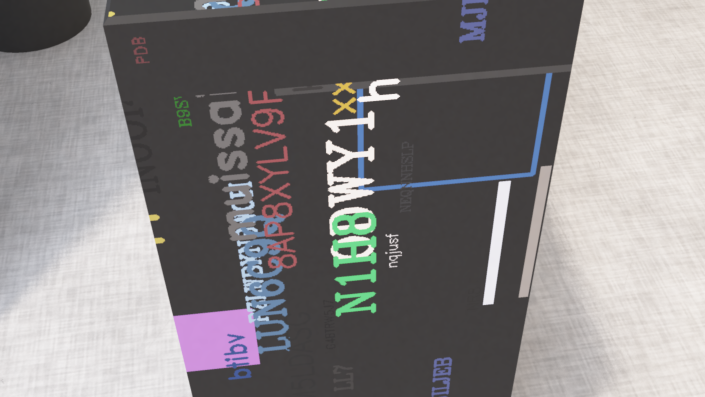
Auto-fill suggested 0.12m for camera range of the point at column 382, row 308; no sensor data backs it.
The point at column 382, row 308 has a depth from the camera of 0.16m.
